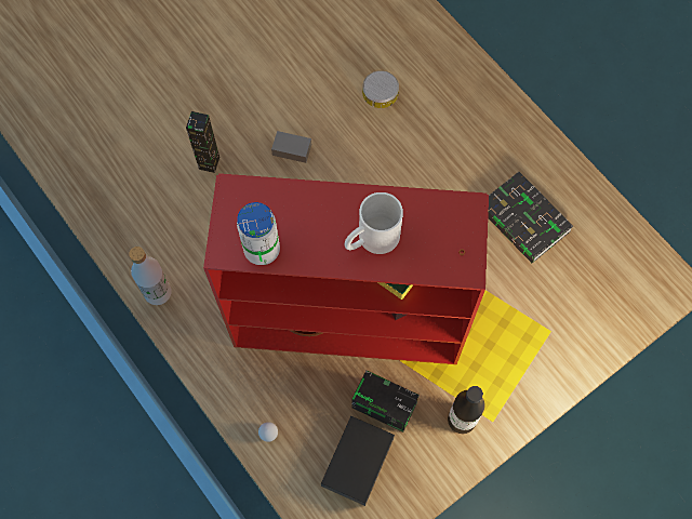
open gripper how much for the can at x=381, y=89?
Roughly 8 cm
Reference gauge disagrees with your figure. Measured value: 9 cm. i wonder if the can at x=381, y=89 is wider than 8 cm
Yep
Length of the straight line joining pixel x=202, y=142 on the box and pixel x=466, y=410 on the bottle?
Roughly 87 cm
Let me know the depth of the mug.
Roughly 189 cm
